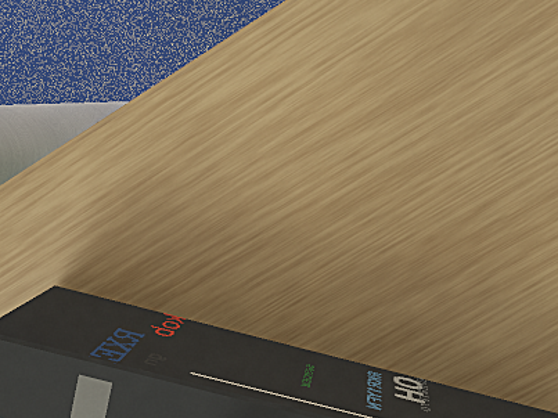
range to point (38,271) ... 19 centimeters
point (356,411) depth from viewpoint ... 15 centimeters
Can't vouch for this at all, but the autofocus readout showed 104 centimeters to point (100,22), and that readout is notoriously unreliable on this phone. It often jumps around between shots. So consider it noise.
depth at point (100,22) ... 114 centimeters
